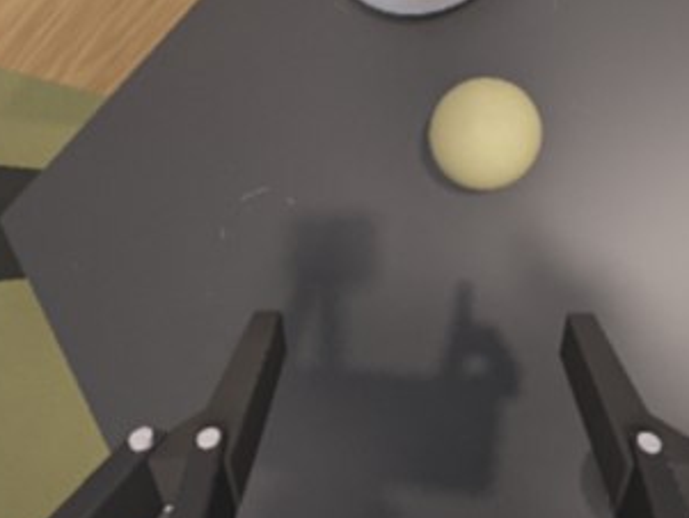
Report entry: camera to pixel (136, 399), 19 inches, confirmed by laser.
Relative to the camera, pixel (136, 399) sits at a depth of 19 inches.
